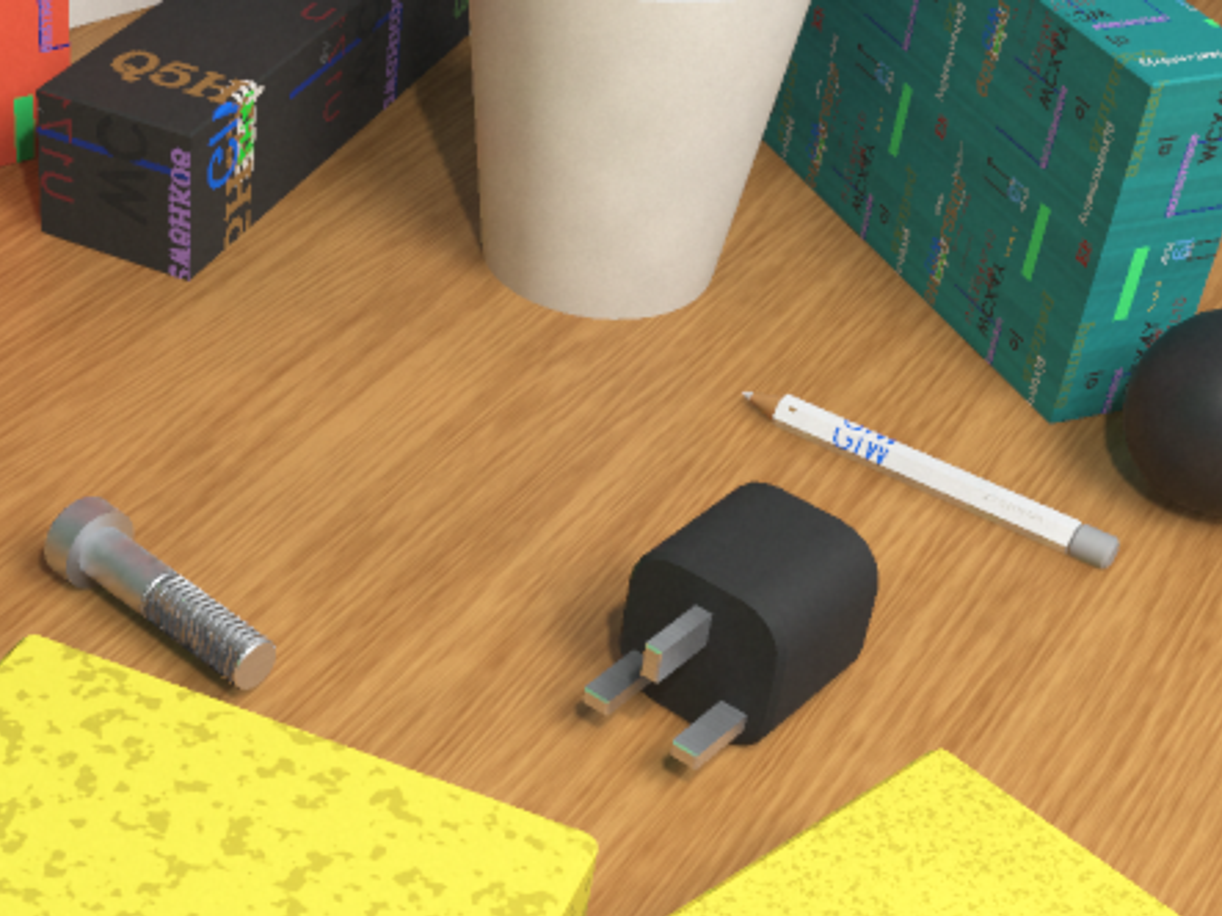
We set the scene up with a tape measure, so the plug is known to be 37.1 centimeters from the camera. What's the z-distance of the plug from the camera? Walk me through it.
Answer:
Depth ~ 37.1 cm (your figure)
There's nothing to calculate: the depth is 37.1 cm.
